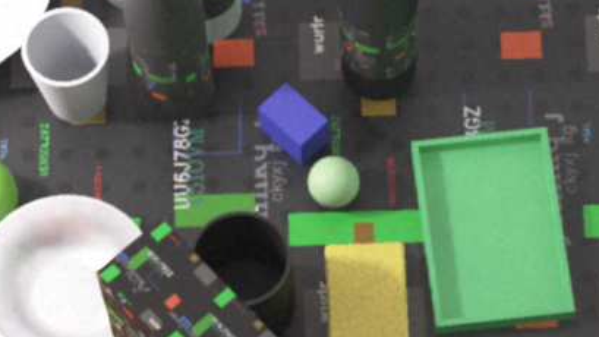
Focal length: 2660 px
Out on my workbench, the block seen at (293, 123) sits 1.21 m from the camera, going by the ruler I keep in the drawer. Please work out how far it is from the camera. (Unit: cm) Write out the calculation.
Depth = 121.0 cm (your figure)
Answer: 121.0 cm
